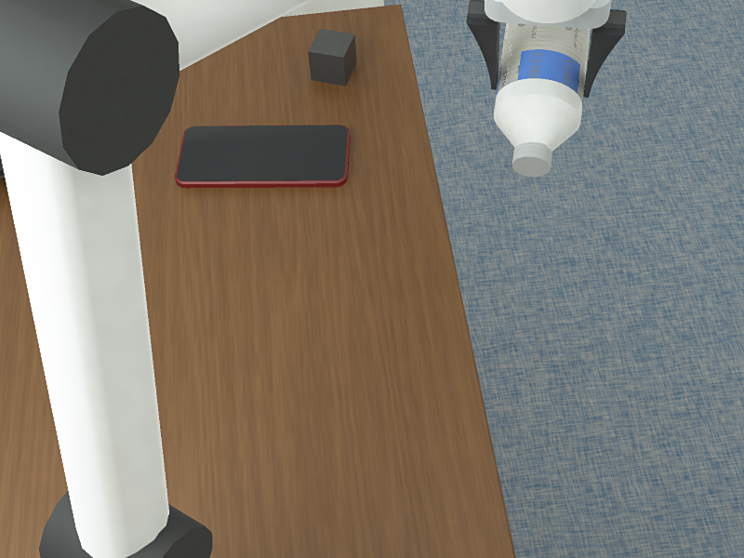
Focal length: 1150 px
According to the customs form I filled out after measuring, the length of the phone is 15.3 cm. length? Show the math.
Real size = 15.3 cm (from the question)
So the length is 15.3 cm.
